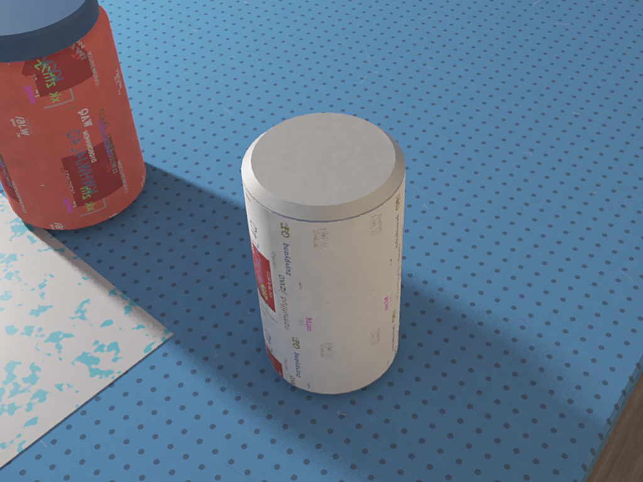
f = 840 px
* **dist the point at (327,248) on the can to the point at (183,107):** 27.7 cm
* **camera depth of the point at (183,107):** 56.9 cm
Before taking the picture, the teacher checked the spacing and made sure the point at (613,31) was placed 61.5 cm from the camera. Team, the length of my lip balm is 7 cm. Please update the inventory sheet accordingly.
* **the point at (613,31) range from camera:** 61.5 cm
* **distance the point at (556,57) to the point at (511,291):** 22.7 cm
